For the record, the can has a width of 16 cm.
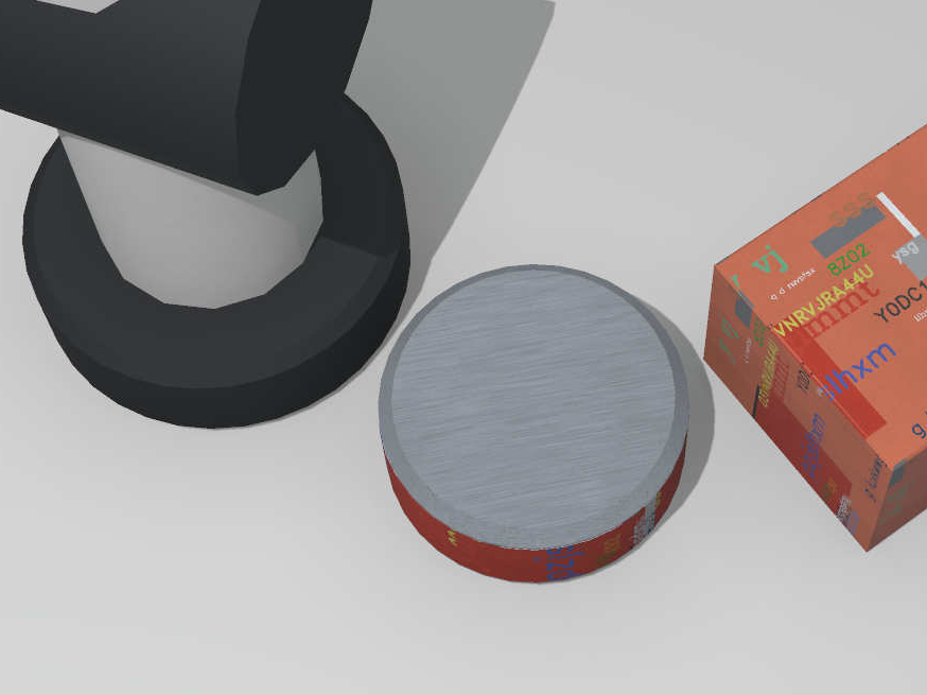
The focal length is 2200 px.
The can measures 16 cm across.
